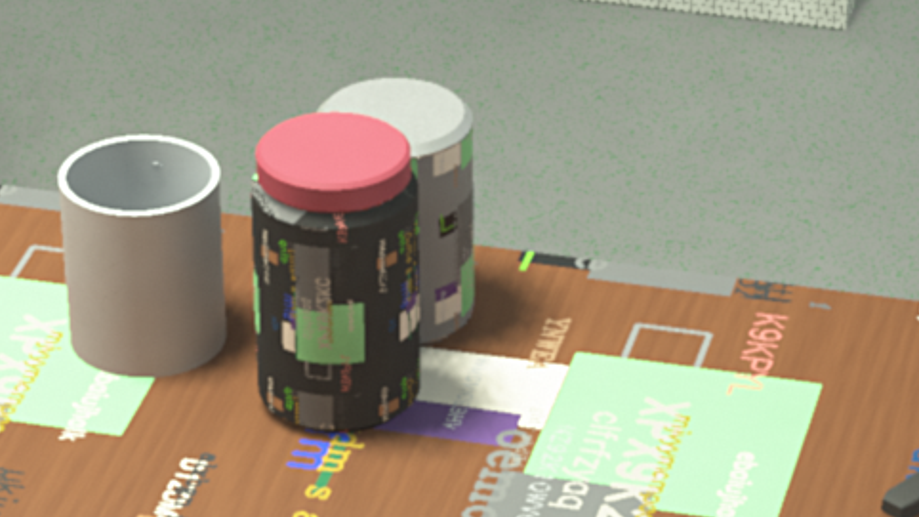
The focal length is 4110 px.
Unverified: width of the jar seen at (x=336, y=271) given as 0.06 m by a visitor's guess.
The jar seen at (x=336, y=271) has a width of 0.07 m.
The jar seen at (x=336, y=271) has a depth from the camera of 1.84 m.
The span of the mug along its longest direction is 0.12 m.
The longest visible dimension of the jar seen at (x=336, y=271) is 0.15 m.
